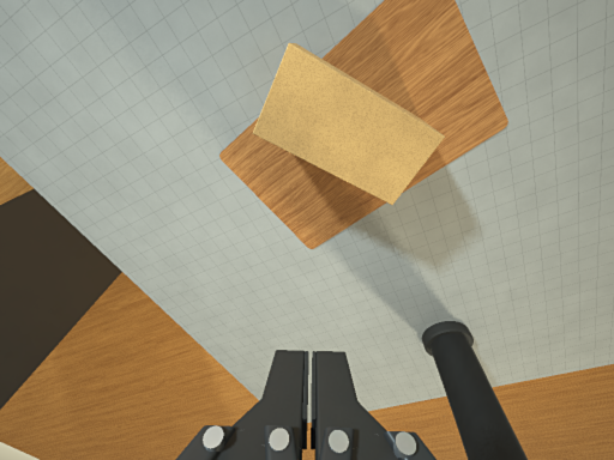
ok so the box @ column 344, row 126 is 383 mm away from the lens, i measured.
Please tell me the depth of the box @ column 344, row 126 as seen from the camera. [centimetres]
38.3
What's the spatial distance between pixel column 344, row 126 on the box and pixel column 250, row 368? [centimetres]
80.3
